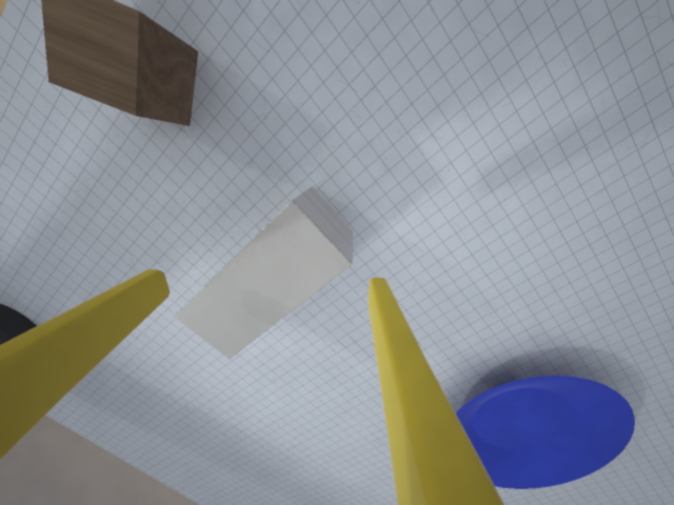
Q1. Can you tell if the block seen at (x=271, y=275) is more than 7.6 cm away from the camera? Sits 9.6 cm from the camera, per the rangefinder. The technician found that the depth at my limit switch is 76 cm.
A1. Yes.

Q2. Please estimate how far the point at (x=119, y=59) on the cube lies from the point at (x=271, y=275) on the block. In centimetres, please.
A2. 9.1 cm.

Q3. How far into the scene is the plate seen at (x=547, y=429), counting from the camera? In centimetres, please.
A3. 17.7 cm.

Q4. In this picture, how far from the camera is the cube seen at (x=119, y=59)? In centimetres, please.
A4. 8.3 cm.

